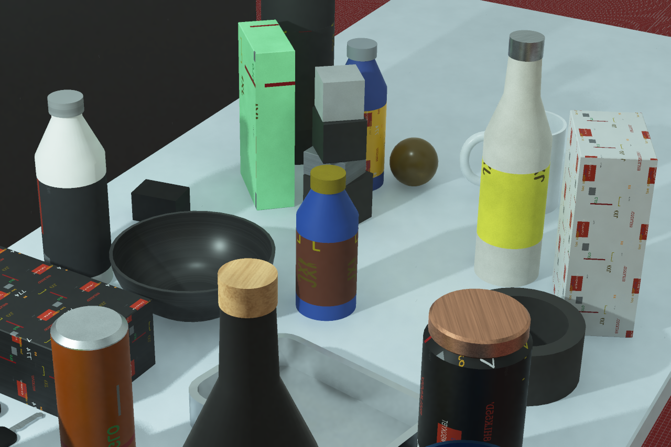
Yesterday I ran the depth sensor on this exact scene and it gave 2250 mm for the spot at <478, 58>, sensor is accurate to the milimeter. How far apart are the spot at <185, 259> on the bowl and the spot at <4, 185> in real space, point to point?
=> 669 mm
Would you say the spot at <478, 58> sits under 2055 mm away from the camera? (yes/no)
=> no
